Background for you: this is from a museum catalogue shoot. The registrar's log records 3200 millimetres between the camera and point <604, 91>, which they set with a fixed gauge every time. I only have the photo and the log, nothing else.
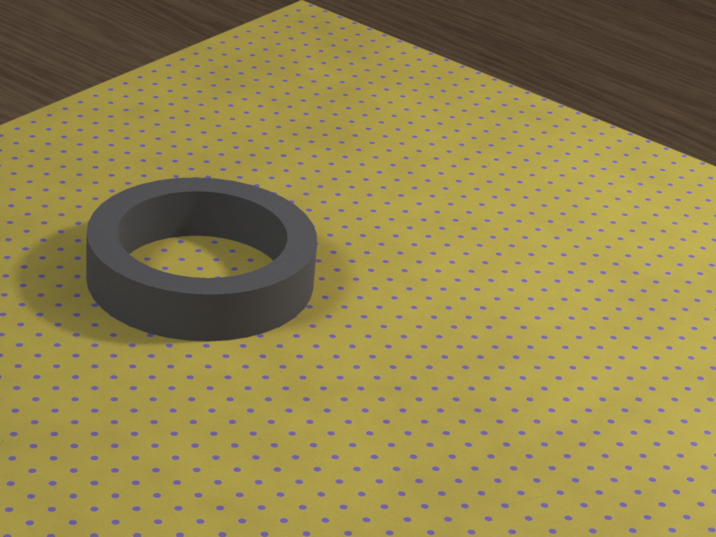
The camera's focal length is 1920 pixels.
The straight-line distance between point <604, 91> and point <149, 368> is 2403 millimetres.
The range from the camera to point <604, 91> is 3200 millimetres.
